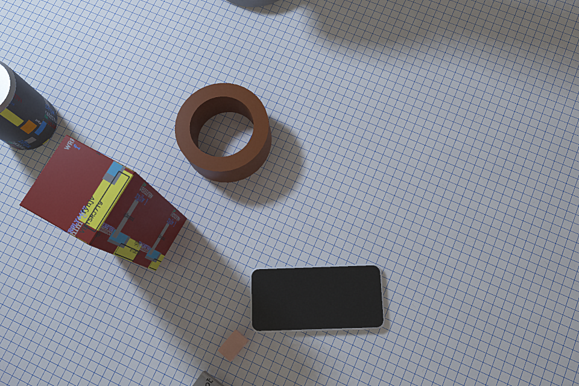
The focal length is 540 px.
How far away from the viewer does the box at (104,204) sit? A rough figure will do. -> 47 cm, roughly.
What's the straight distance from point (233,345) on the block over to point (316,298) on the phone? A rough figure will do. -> The distance is about 11 cm.
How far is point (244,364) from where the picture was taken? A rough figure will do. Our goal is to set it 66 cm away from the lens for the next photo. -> About 62 cm.
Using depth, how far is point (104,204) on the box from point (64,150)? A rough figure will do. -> About 6 cm apart.
